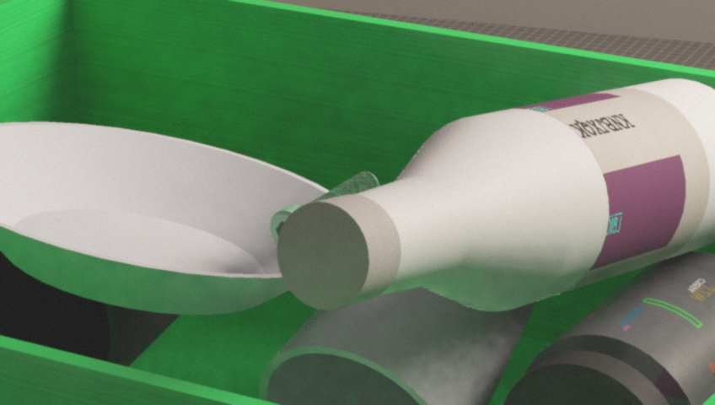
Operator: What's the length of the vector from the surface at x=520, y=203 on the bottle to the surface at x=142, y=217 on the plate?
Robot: Approximately 0.2 m.
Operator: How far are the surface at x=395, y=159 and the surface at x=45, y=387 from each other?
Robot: Roughly 0.304 m in a straight line.
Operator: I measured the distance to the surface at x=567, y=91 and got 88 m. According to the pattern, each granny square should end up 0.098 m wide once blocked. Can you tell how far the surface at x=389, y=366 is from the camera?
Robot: Looks like 0.837 m.
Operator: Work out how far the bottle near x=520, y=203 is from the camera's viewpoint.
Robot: Maybe 0.77 m.
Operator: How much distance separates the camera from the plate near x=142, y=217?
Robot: About 0.927 m from the camera.
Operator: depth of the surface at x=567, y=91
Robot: Roughly 0.958 m. The 88 m figure must have the wrong number or unit.
